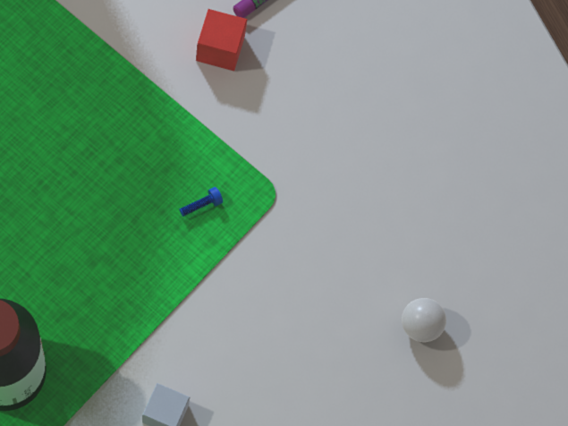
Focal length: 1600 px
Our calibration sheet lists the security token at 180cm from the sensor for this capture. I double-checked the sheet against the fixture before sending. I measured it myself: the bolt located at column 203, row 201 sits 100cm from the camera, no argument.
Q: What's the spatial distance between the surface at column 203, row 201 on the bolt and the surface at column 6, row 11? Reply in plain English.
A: Straight line: 18.6cm.
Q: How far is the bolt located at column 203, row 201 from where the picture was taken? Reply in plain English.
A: Depth: 100cm.
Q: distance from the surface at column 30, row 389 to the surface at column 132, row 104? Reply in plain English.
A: It comes to 20.5cm.
